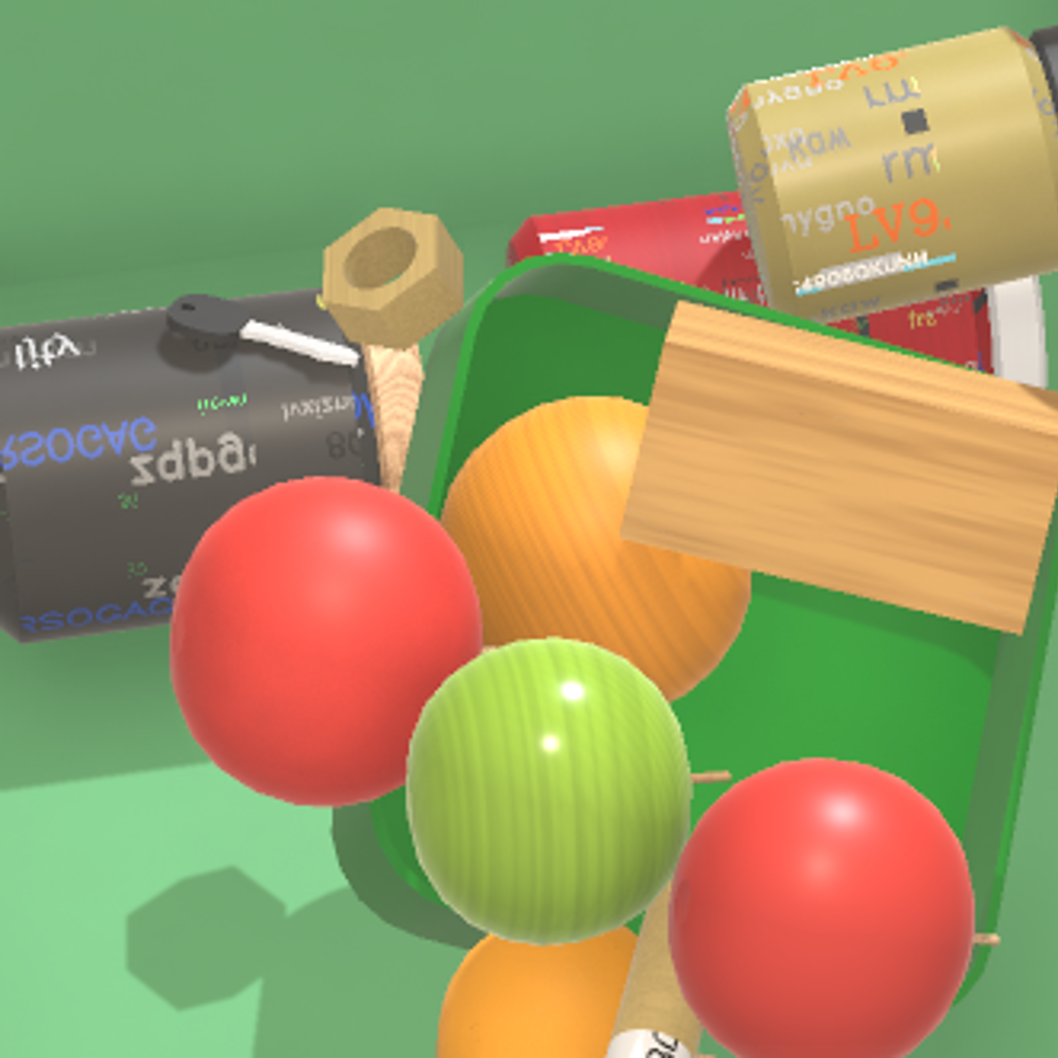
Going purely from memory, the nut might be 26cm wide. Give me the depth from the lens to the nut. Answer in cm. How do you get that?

Physical size ≈ 3.6 cm
Opposite edges: (335, 322), (448, 238)
Apparent size = √((448 - 335)² + (322 - 238)²) = 141 px
Focal length ≈ 7610 px
Distance = focal length · physical size / apparent size = 7610 · 3.6 / 141 = 194.3 cm
